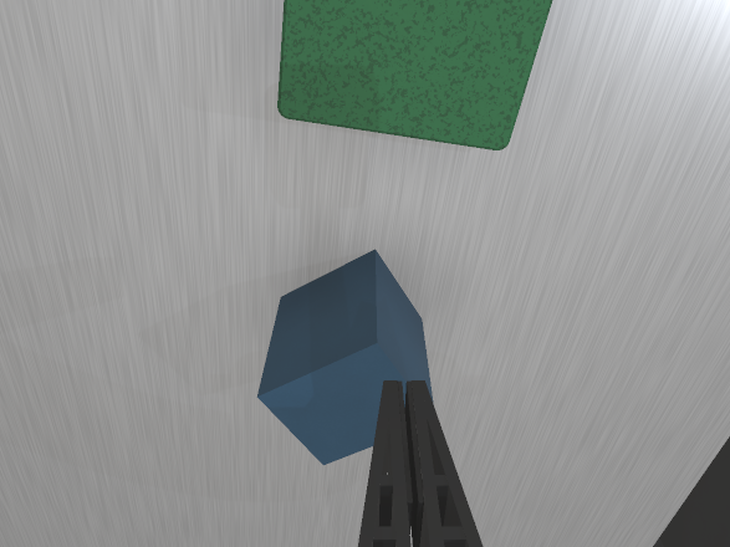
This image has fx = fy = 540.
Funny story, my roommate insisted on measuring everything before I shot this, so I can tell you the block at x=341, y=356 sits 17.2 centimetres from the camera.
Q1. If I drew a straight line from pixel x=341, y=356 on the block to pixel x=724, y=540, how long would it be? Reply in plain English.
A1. 67.8 centimetres

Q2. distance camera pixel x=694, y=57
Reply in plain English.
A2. The depth is 17.7 centimetres.

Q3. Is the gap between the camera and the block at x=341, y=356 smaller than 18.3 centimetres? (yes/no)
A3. Yes.

